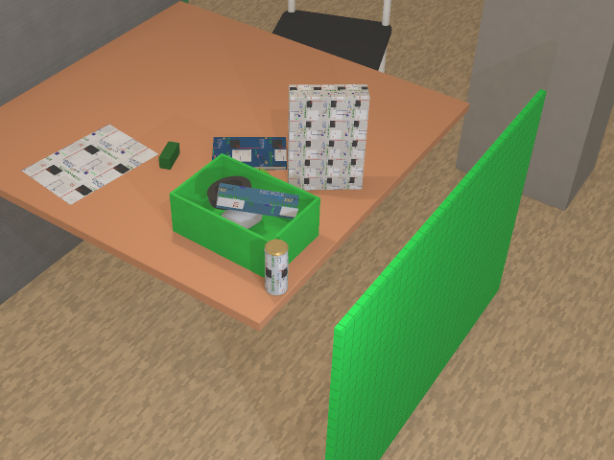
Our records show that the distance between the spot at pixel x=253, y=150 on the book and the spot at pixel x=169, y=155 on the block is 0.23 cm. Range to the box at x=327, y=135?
approx. 2.2 meters
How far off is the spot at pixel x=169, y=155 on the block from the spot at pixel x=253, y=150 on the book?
0.23 cm can't be right. It looks like about 0.23 meters.
